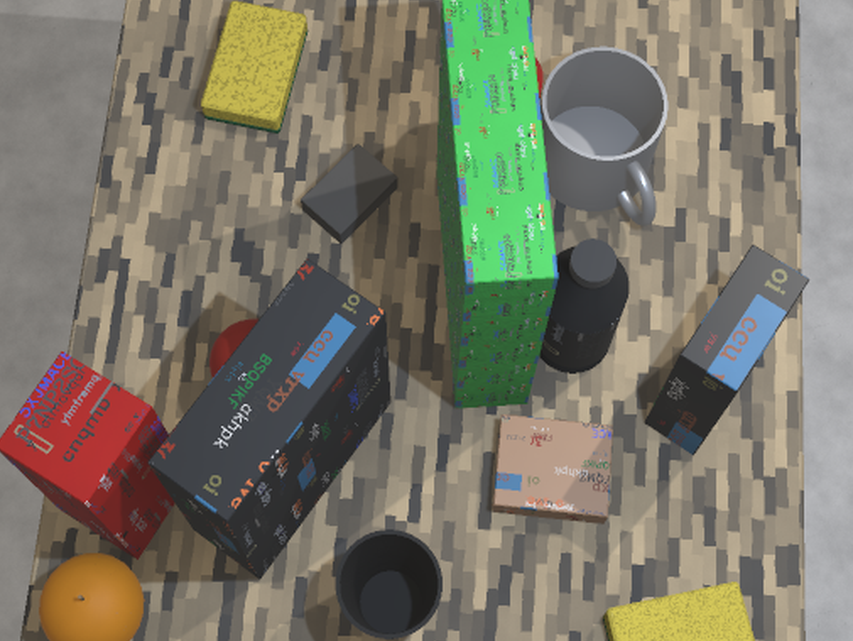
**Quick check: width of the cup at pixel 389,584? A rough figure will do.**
I'd put it at 0.07m.

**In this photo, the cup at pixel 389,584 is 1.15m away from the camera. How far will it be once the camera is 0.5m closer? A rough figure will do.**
That would be 0.65m.

